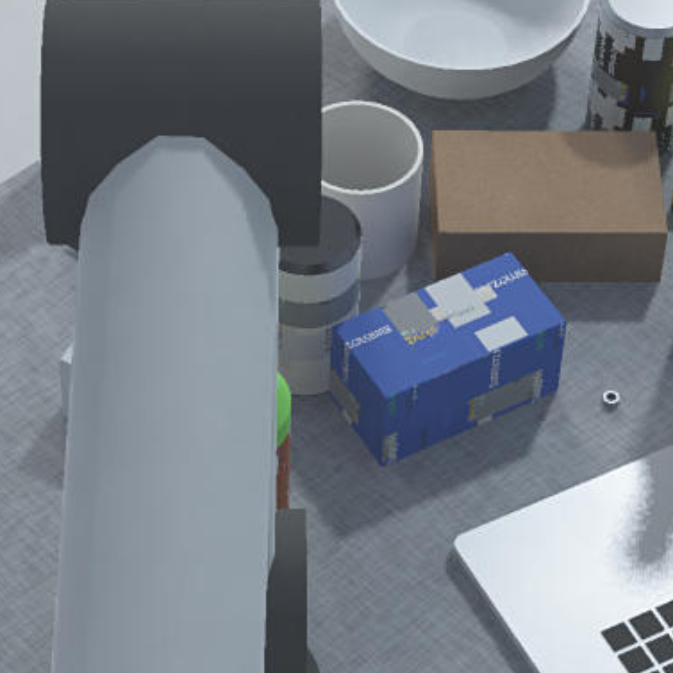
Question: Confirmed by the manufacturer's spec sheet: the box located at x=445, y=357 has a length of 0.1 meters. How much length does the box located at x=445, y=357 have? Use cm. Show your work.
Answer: Real size = 10.0 cm (as stated)
Answer: 10.0 cm
